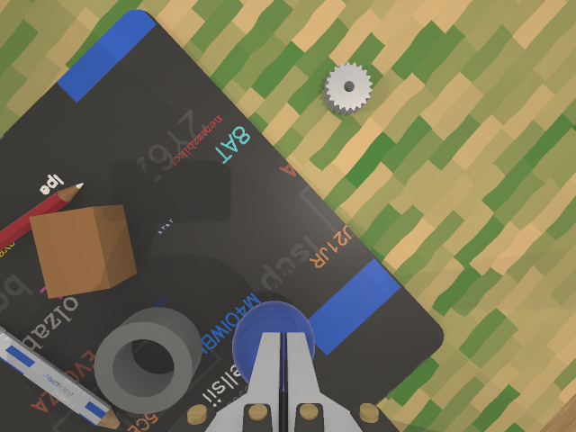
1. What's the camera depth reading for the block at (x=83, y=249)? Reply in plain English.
In camera coordinates, the block at (x=83, y=249) has a depth of 0.133 m.
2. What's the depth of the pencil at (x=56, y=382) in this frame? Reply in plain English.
The pencil at (x=56, y=382) is at a depth of 0.155 m.
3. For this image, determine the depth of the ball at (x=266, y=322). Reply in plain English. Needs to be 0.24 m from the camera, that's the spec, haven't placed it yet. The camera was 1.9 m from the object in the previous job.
In camera coordinates, the ball at (x=266, y=322) has a depth of 0.131 m.
